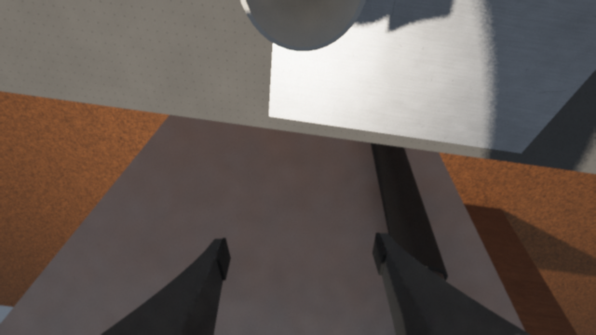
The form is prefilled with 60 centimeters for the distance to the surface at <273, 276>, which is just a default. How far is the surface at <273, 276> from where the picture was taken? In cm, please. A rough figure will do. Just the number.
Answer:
51
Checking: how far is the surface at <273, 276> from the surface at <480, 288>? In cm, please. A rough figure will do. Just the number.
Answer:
41
